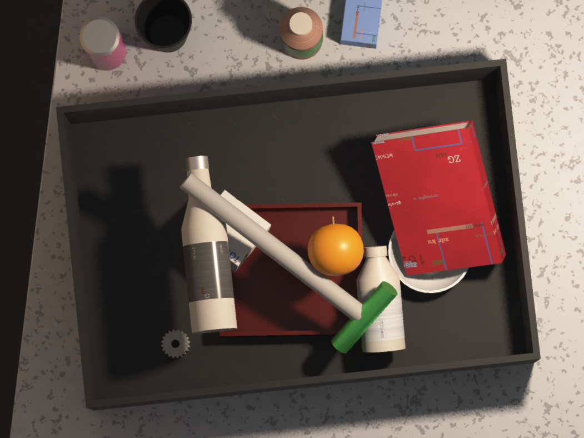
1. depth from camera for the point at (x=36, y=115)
roughly 462 cm
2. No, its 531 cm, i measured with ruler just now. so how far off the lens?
531 cm
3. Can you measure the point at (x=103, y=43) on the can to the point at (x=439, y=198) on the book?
roughly 56 cm
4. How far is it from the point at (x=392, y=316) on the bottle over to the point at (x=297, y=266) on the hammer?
roughly 17 cm
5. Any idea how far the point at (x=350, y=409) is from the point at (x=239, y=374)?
roughly 18 cm
